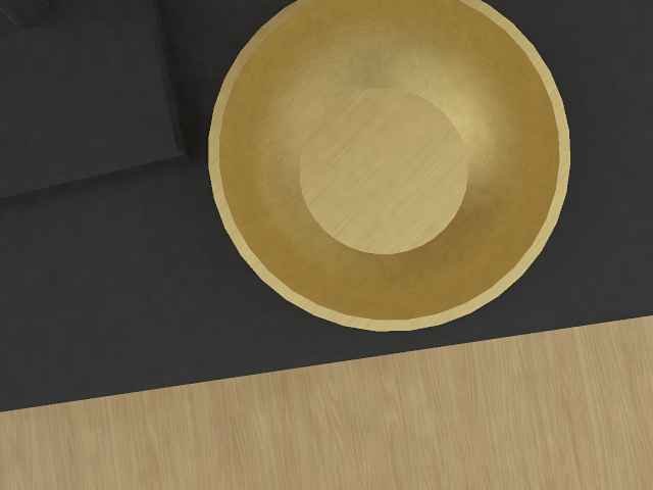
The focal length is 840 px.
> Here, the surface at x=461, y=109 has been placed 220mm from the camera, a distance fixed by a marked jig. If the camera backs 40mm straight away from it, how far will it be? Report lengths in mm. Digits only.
260
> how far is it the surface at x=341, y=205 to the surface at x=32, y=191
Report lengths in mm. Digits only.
80
